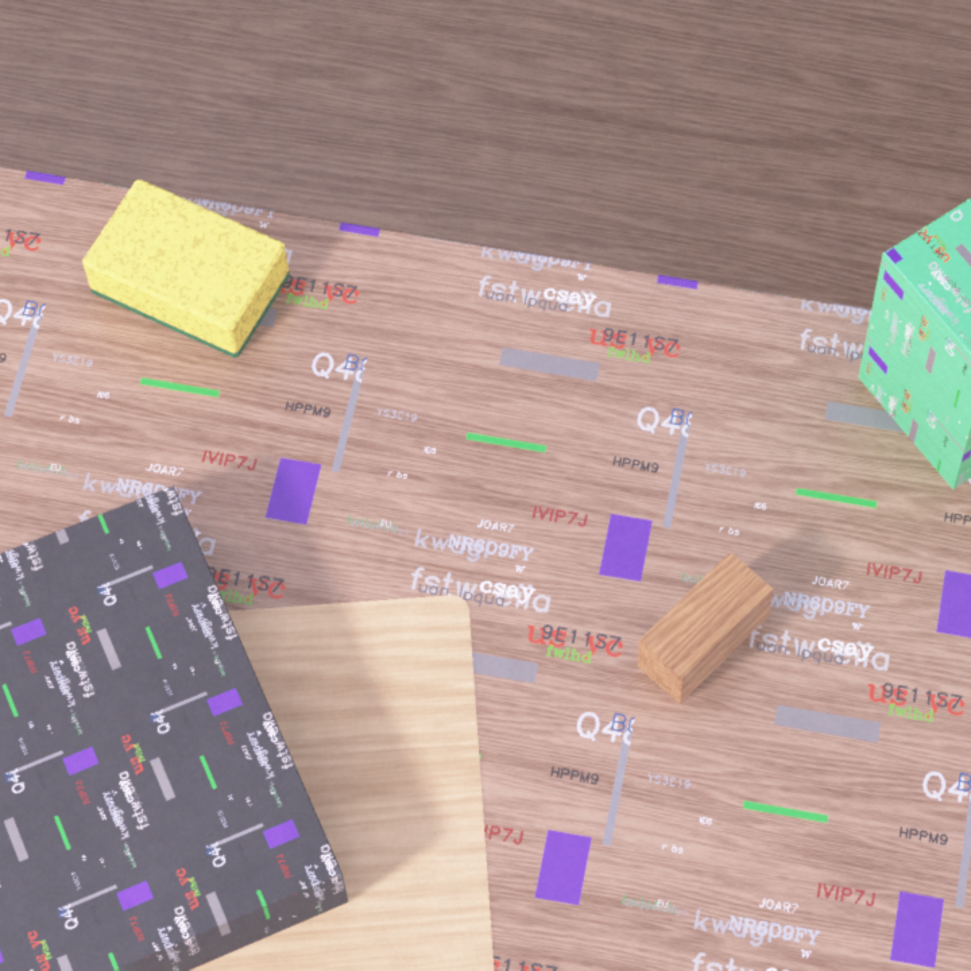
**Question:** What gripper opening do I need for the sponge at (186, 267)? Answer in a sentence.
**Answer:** The width across the sponge at (186, 267) works out to 0.08 meters.

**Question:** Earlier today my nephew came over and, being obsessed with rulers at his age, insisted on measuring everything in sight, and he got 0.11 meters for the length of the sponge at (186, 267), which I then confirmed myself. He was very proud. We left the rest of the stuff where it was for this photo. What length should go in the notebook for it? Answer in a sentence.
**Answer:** The true length of the sponge at (186, 267), not its pixel size, is 0.11 meters.

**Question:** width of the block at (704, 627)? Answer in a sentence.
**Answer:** In reality, the block at (704, 627) is 0.04 meters wide.

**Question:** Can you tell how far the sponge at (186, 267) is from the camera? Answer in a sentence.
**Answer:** The camera is separated from the sponge at (186, 267) by 1.73 meters.

